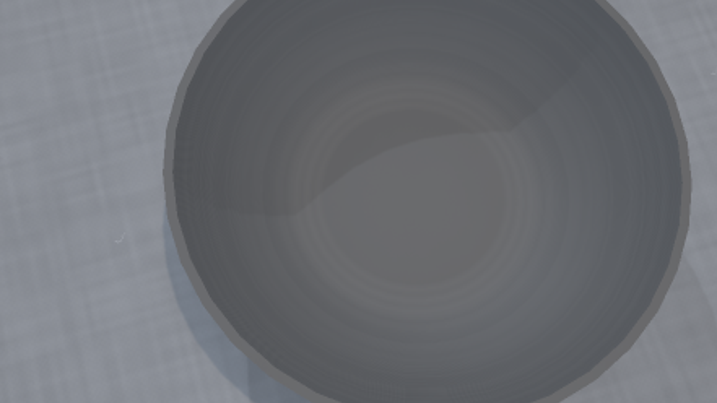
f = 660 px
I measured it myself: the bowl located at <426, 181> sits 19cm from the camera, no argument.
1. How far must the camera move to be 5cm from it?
14cm
